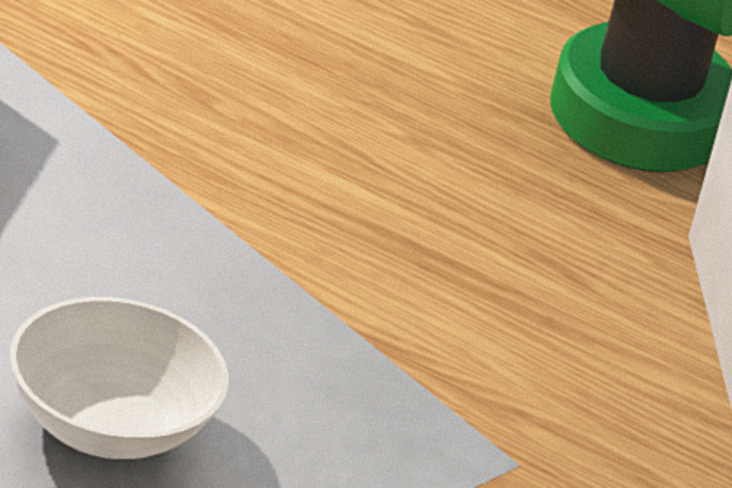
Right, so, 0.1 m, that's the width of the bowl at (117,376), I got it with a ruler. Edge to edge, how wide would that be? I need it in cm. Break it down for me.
Actual span: about 10.0 cm, as given
No estimate is needed, so the answer is 10.0 cm.
